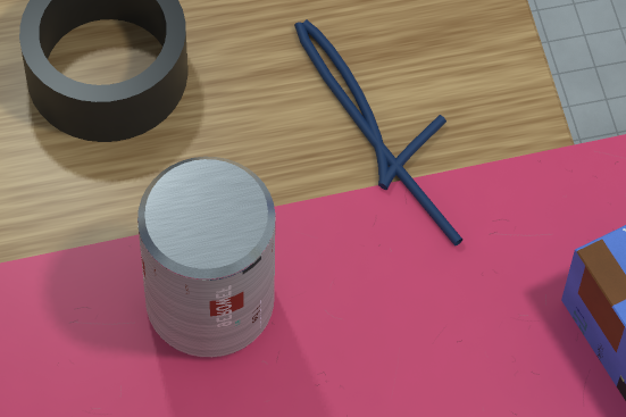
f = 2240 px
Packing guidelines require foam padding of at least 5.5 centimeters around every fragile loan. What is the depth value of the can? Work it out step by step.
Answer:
Real size ≈ 7.1 cm
Endpoints: (141, 257), (274, 257)
Size in pixels = 274 − 141 = 133 px
Distance = focal length × real size ÷ size in pixels = 2240 × 7.1 ÷ 133 = 119.6 cm
